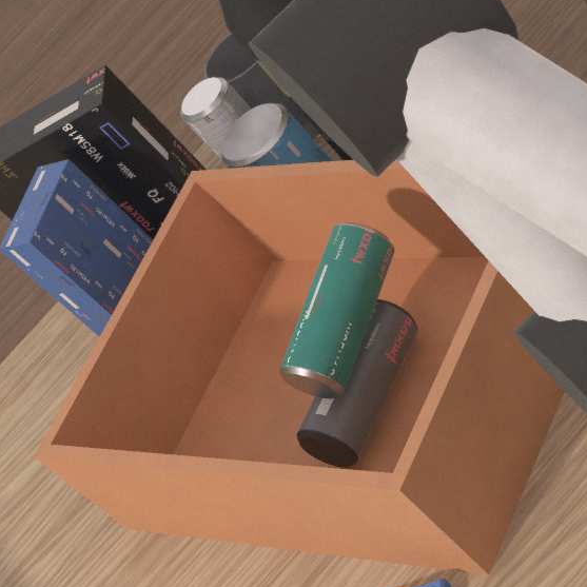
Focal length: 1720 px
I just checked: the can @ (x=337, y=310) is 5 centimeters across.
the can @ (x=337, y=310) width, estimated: 5 centimeters
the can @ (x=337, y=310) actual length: 13 centimeters
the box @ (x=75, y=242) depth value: 145 centimeters
